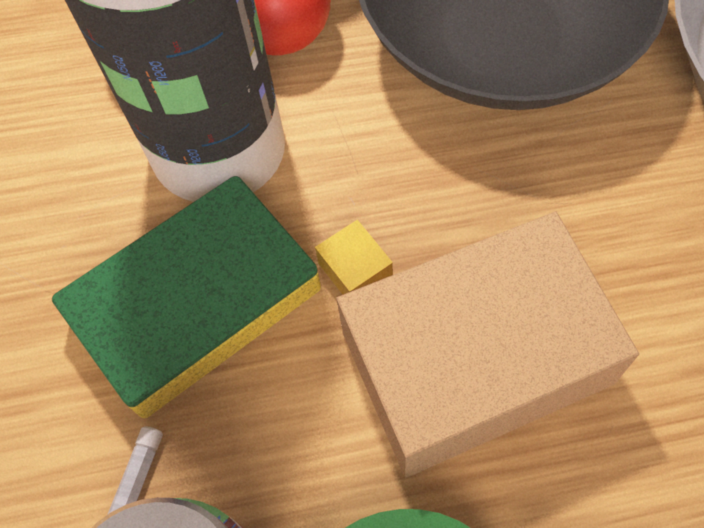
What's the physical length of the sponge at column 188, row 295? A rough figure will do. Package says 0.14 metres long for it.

Along its longest axis, the sponge at column 188, row 295 measures 0.14 metres.

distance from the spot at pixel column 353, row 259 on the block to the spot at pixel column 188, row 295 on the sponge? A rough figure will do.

A straight line from the spot at pixel column 353, row 259 on the block to the spot at pixel column 188, row 295 on the sponge would be 0.11 metres long.

